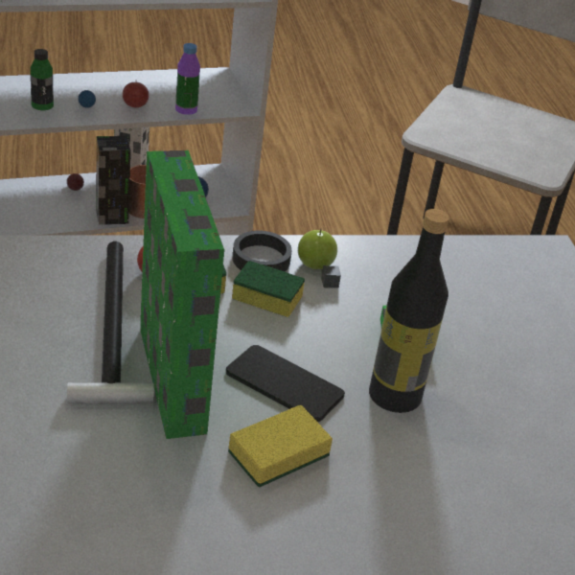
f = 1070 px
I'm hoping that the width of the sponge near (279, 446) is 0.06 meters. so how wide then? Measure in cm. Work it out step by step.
Distance ≈ 135.6 cm
Edges: (267, 417), (292, 472)
Span in the image = √((292 - 267)² + (472 - 417)²) = 60 px
True span = distance · span in the image / focal length = 135.6 · 60 / 1070 = 7.6 cm
